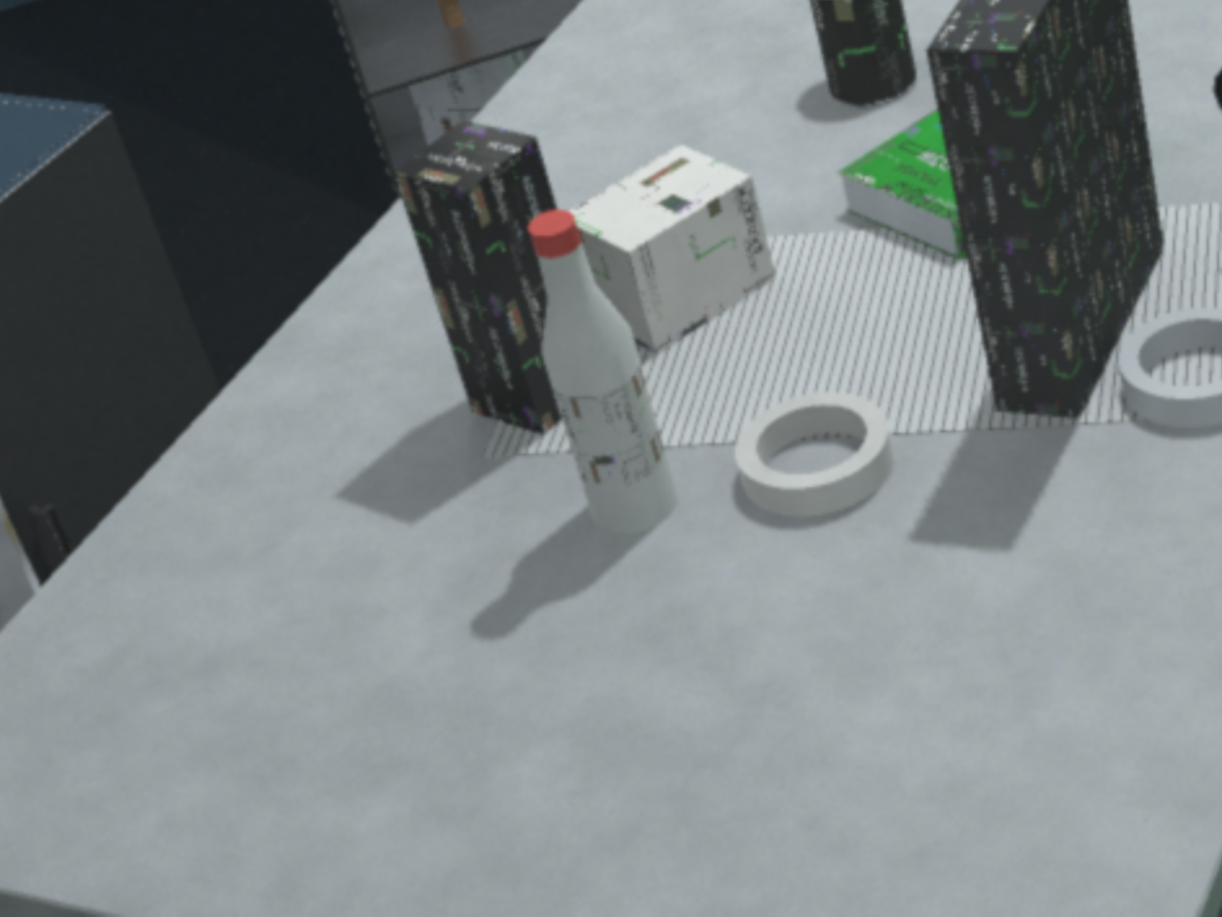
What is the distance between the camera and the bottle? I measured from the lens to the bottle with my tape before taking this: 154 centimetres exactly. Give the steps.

Distance from the camera = 154.0 cm (given)
There's nothing to calculate: the depth is 154.0 cm.
